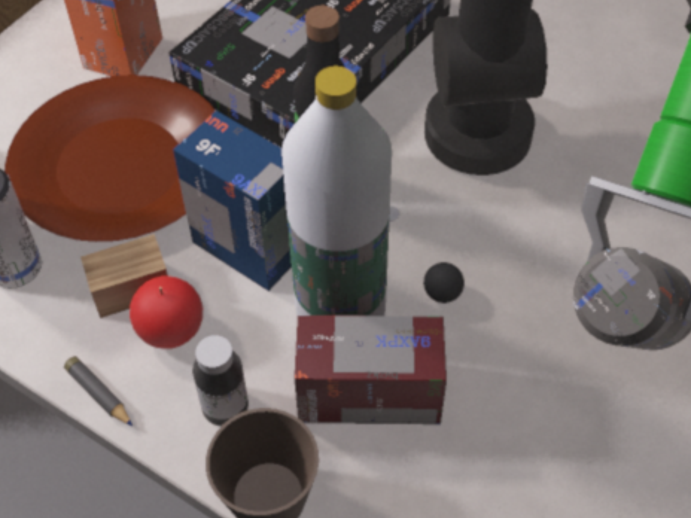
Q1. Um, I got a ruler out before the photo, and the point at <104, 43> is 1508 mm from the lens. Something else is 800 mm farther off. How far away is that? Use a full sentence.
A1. Going by the figure you gave, it's 2308 mm.

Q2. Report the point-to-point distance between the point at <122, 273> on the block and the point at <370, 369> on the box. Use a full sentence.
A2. The Euclidean distance from the point at <122, 273> on the block to the point at <370, 369> on the box measures 344 mm.

